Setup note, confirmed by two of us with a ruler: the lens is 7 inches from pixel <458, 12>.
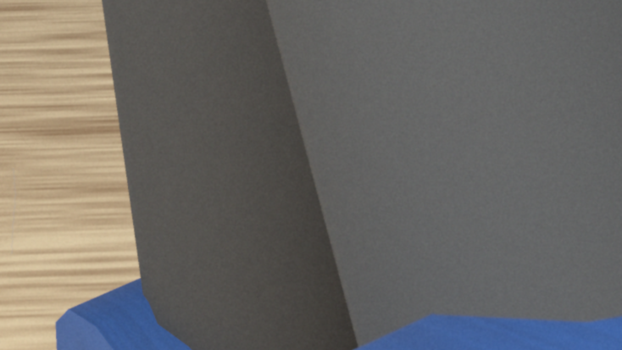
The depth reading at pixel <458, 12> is 7 inches.
